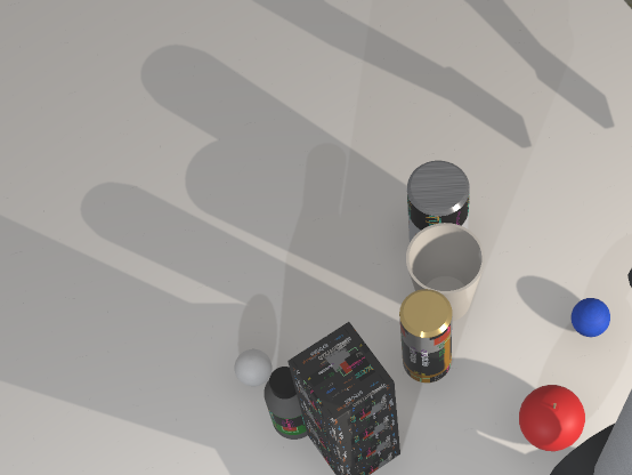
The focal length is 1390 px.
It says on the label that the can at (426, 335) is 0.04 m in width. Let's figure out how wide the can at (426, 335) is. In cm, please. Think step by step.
Actual size ≈ 4.0 cm (as stated)
No estimate is needed, so the answer is 4.0 cm.
